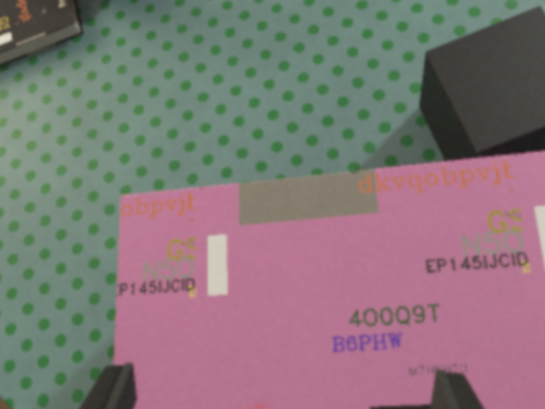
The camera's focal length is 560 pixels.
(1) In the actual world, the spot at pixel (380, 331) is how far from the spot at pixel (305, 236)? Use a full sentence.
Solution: The segment joining the spot at pixel (380, 331) and the spot at pixel (305, 236) has a length of 40 millimetres.
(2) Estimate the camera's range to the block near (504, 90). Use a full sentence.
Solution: Along the camera's viewing axis, the block near (504, 90) is 238 millimetres out.
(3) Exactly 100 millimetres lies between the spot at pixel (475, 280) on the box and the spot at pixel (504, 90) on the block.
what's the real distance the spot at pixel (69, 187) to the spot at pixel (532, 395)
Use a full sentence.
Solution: Going straight from the spot at pixel (69, 187) to the spot at pixel (532, 395) covers 257 millimetres.
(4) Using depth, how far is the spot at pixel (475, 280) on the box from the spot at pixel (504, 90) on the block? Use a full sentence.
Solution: Measured in 3D, the distance from the spot at pixel (475, 280) on the box to the spot at pixel (504, 90) on the block is 100 millimetres.
